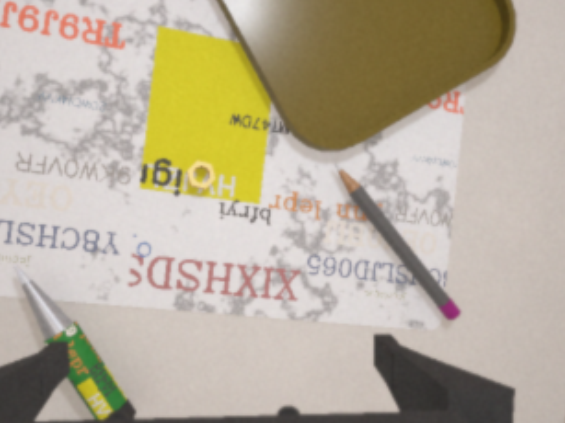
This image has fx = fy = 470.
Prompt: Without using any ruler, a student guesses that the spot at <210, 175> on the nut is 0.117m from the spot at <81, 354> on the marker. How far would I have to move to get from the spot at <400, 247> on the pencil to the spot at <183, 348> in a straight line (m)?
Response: 0.132m

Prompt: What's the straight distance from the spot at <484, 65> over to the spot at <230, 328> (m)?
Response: 0.21m

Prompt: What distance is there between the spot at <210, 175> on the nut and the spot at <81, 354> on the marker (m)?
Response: 0.107m

